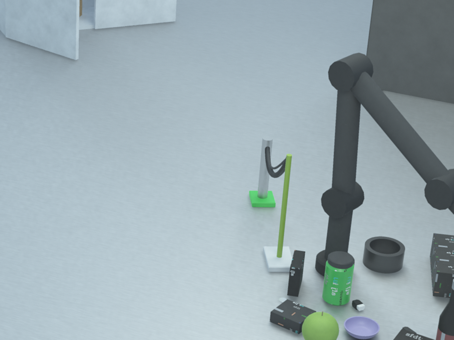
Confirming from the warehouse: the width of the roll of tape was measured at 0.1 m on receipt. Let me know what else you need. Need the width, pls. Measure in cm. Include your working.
Actual size ≈ 10.0 cm (as stated)
There's nothing to calculate: the width is 10.0 cm.
